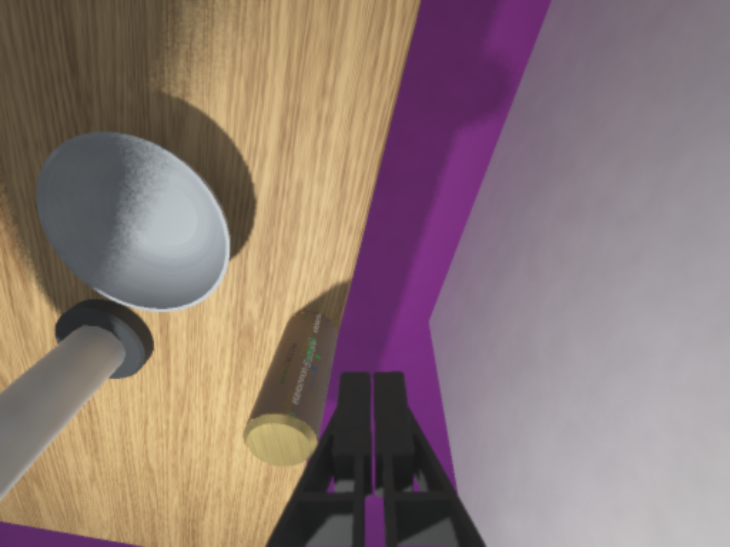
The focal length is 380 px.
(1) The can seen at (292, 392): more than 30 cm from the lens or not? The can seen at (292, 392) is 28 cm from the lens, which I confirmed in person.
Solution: No
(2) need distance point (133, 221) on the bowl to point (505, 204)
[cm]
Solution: 82
